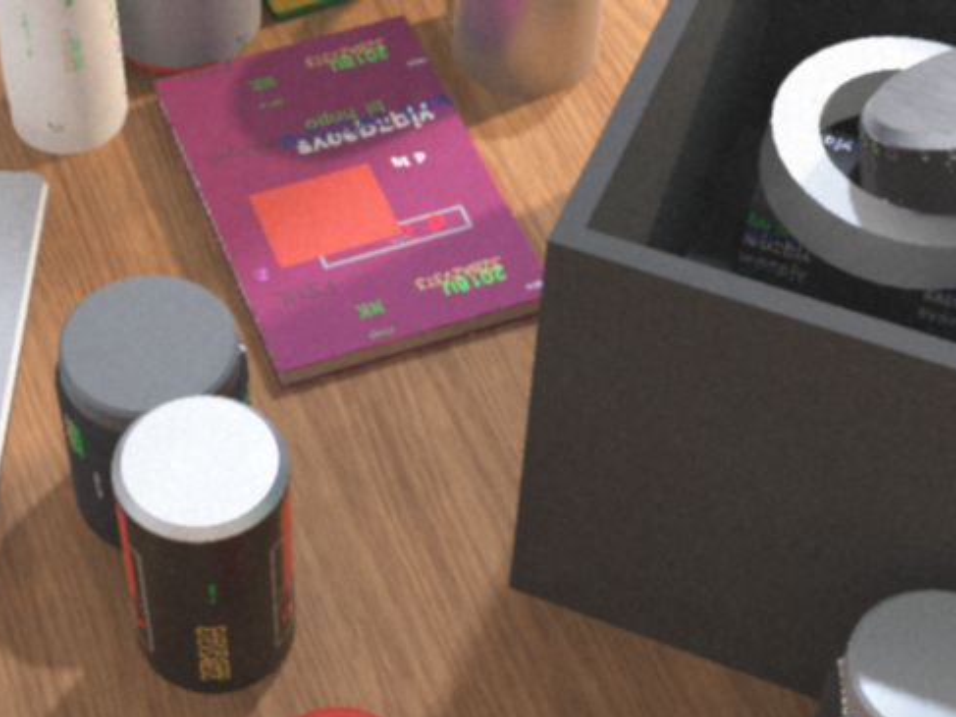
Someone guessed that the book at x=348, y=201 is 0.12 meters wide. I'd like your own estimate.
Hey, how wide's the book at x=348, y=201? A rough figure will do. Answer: 0.13 meters
